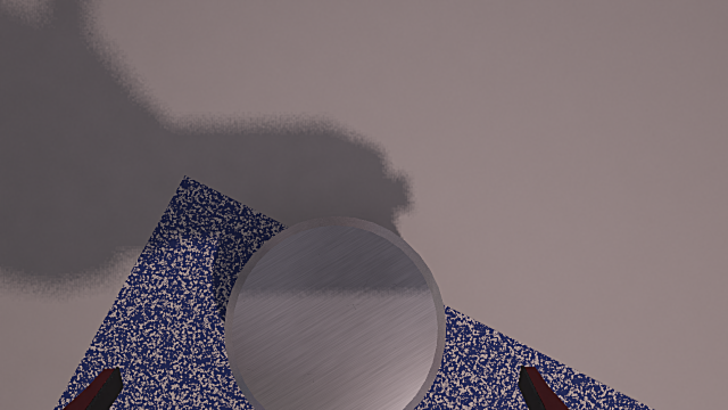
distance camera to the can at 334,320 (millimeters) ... 172
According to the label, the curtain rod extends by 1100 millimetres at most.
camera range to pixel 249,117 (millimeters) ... 218
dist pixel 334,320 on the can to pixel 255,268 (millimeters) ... 36
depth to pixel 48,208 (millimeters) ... 210
